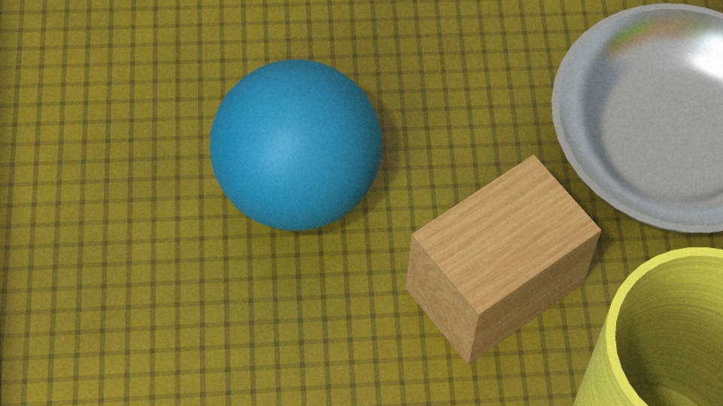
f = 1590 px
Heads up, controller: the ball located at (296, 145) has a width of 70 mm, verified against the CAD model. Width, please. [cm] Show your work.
Physical span ≈ 7.0 cm (from the question)
Answer: 7.0 cm
